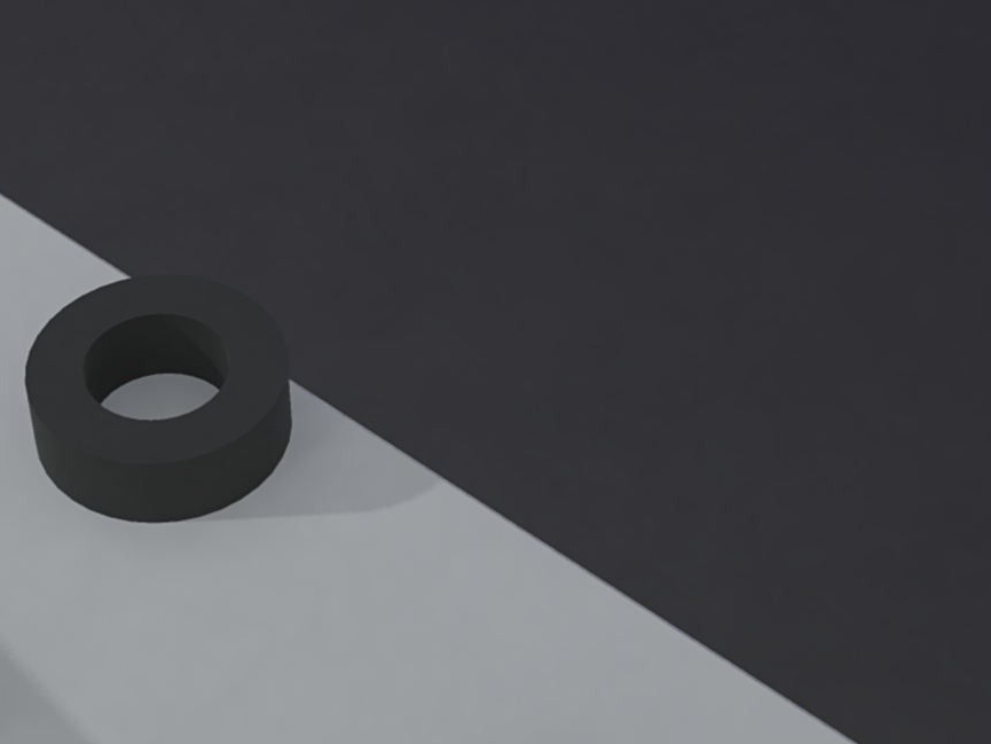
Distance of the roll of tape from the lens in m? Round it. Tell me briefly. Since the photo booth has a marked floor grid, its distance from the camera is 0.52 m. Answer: You said it's 0.52 m.
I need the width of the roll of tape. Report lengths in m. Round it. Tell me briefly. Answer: 0.05 m wide.
